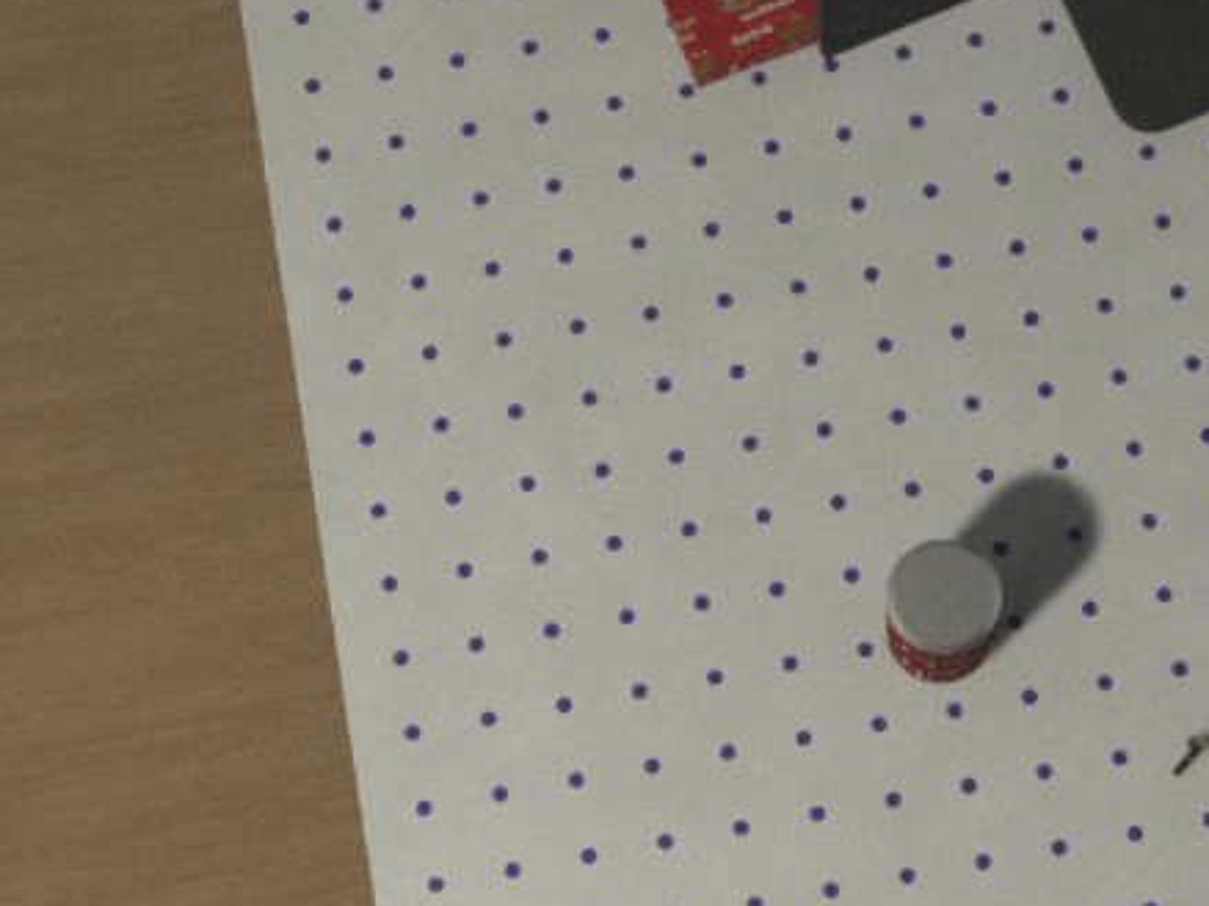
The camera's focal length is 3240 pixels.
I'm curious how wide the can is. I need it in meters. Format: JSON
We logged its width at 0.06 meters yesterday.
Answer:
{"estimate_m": 0.06}
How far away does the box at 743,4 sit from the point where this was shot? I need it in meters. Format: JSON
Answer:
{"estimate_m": 1.89}
